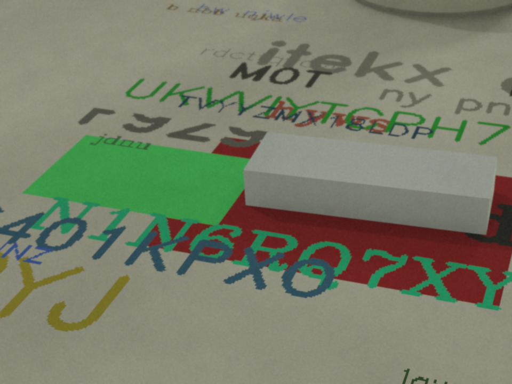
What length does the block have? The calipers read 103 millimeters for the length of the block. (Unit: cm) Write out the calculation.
Actual size ~ 10.3 cm (given)
There's nothing to calculate: the length is 10.3 cm.
